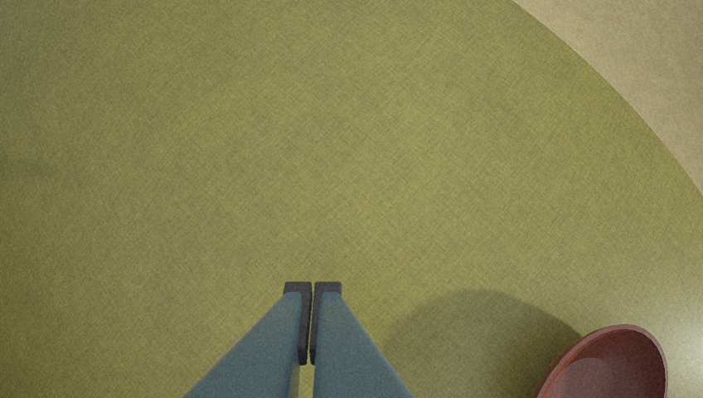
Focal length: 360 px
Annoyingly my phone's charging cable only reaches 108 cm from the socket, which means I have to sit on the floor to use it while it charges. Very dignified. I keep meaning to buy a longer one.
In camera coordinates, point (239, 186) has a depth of 22.3 cm.
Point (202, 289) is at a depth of 21.1 cm.
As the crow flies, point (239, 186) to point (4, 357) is 29.6 cm.
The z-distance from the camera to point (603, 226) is 20.8 cm.
